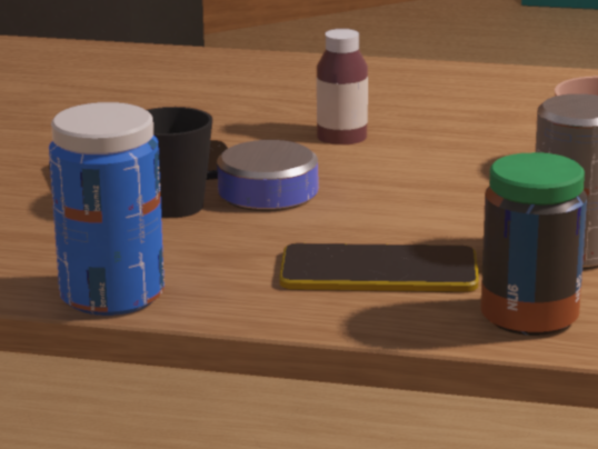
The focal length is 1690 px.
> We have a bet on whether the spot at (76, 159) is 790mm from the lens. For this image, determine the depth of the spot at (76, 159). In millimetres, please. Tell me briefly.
Approximately 1175mm.
